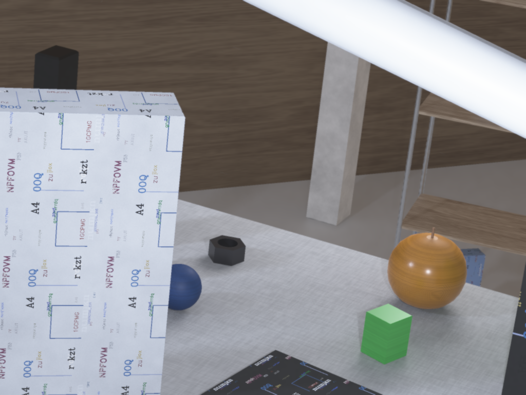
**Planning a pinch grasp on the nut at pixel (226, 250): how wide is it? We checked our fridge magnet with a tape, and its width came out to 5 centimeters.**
Around 4 centimeters.

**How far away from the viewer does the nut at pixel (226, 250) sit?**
Around 157 centimeters.

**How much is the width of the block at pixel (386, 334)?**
Around 4 centimeters.

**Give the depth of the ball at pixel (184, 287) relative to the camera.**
Around 145 centimeters.

